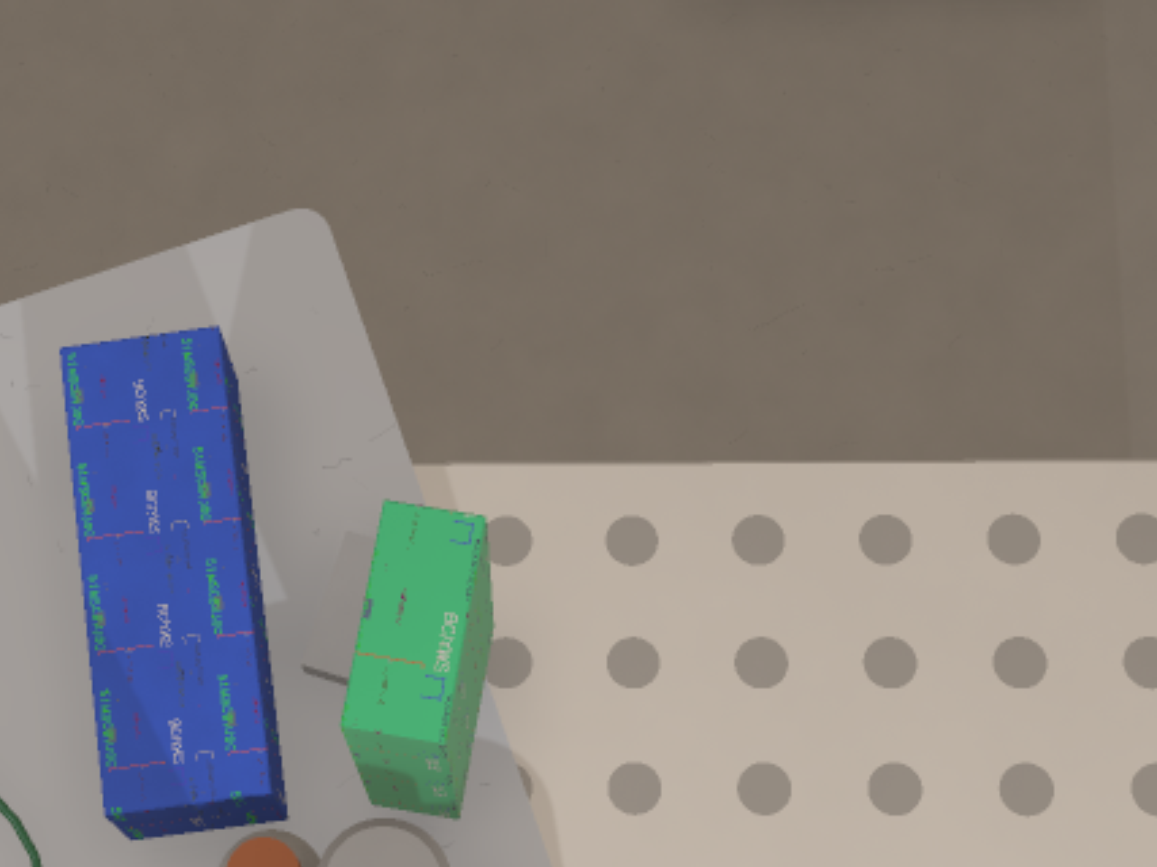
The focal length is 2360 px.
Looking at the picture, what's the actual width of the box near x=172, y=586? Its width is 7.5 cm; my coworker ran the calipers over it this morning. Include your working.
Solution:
Physical size ≈ 7.5 cm (your figure)
There's nothing to calculate: the width is 7.5 cm.
